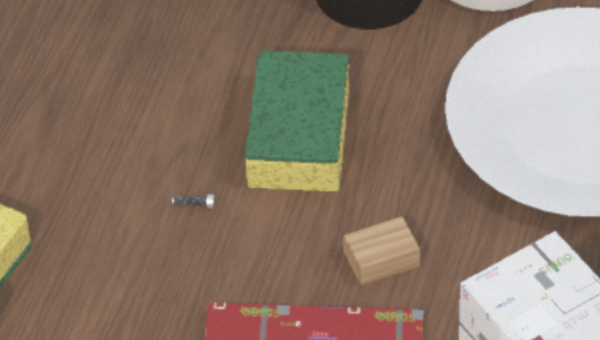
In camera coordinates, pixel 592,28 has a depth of 1.65 m.
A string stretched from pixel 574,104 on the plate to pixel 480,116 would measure 0.06 m.
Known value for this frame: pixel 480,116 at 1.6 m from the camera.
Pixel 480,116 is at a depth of 1.6 m.
